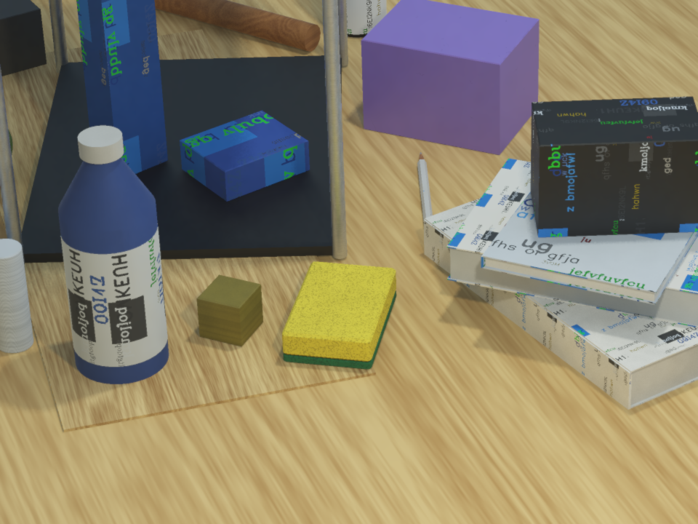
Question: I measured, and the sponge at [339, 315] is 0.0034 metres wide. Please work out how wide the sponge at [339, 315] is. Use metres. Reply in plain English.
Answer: Roughly 0.07 metres. The 0.0034 metres figure must have the wrong number or unit.

